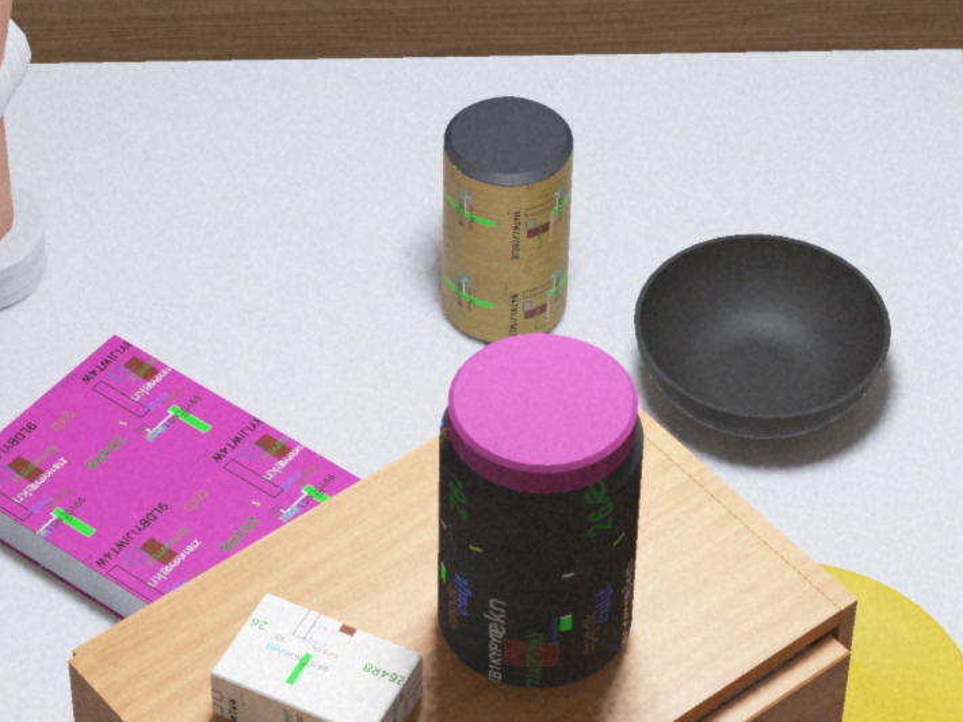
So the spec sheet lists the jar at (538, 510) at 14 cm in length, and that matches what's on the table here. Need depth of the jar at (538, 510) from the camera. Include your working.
Real size ≈ 14.0 cm (given)
Opposite edges: (537, 687), (543, 334)
Size in pixels = √((543 - 537)² + (687 - 334)²) = 353 px
Focal length ≈ 3630 px
Depth = focal length × real size / size in pixels = 3630 × 14.0 / 353 = 144.0 cm
